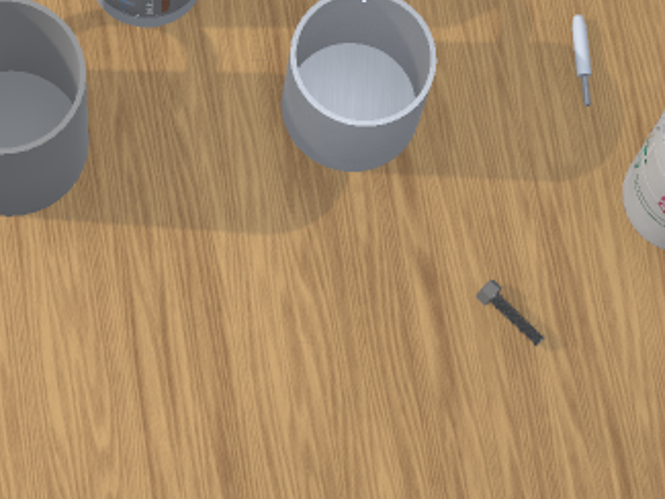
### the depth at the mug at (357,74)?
1.45 meters

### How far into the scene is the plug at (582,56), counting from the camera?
1.46 meters

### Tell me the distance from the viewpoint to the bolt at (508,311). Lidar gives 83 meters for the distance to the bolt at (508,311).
That 83 meters doesn't fit this picture. I'd estimate 1.41 meters.

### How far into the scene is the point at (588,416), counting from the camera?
1.41 meters

